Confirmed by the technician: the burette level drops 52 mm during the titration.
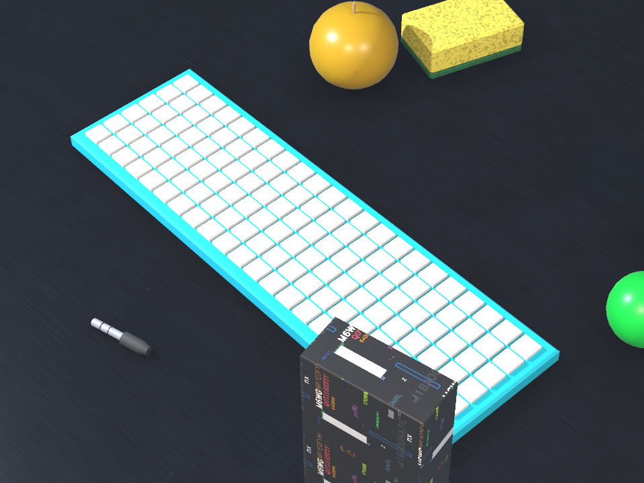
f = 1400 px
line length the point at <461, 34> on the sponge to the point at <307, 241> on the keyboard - 267 mm.
